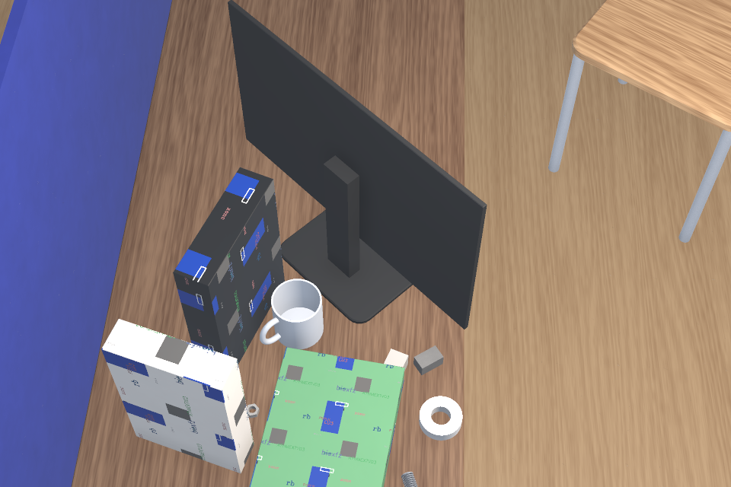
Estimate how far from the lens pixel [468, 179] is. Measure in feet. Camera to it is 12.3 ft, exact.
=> 12.3 ft
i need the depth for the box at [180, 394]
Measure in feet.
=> around 6.6 ft
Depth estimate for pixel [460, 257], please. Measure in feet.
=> around 6.9 ft
